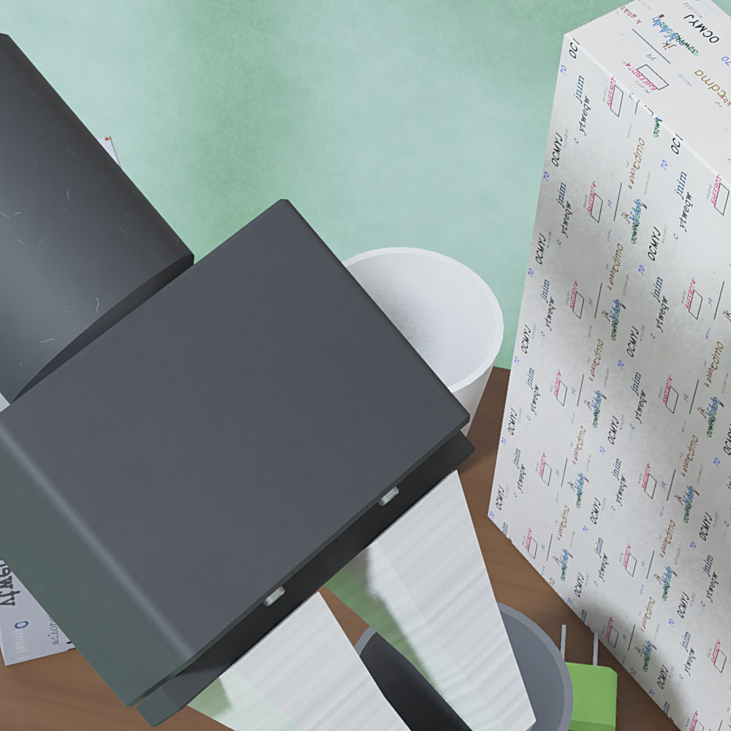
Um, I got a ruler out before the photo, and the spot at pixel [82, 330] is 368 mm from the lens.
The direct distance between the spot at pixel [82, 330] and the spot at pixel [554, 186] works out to 273 mm.
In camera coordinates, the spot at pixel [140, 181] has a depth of 1155 mm.
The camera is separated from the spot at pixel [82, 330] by 368 mm.
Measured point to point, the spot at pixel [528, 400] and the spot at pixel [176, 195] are 498 mm apart.
